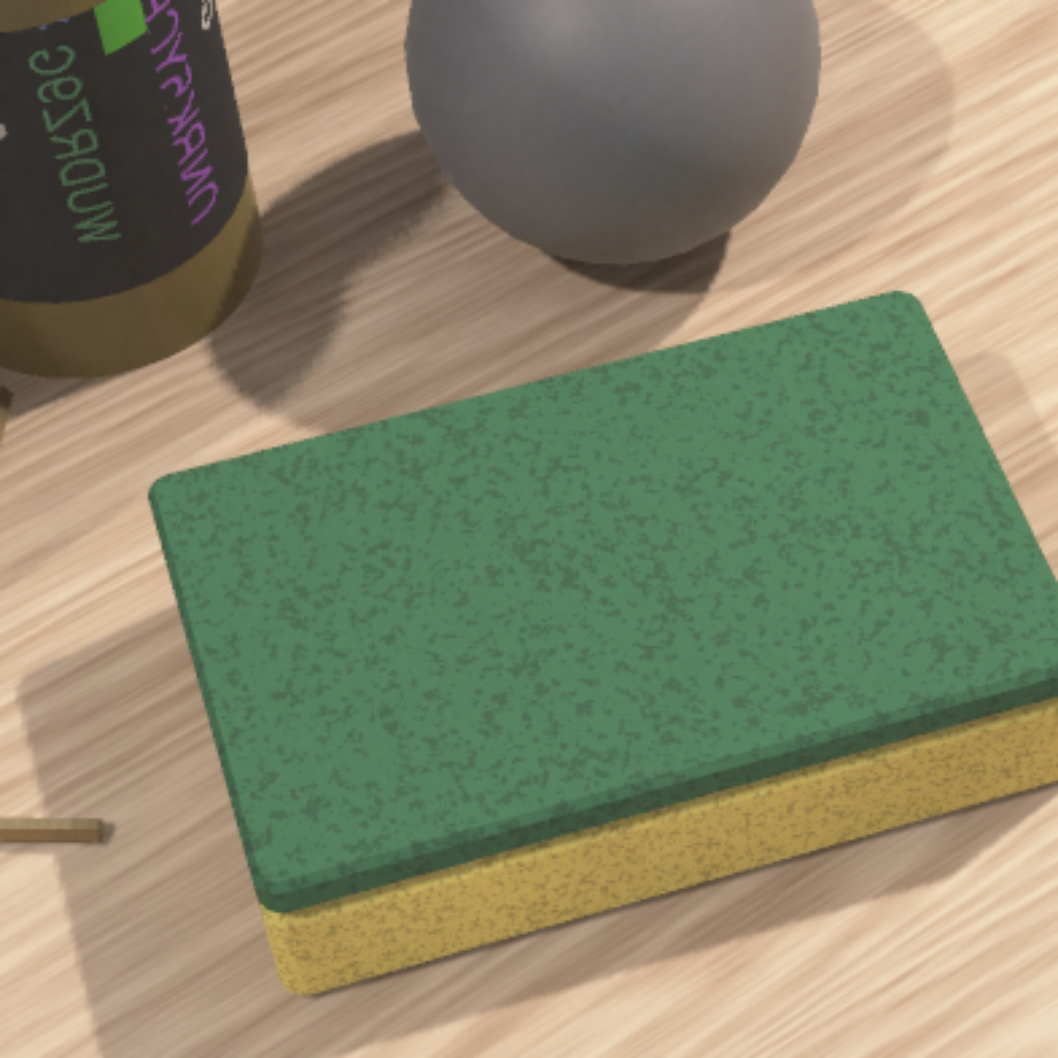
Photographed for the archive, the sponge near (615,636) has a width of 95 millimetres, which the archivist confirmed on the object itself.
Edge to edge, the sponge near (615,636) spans 95 millimetres.
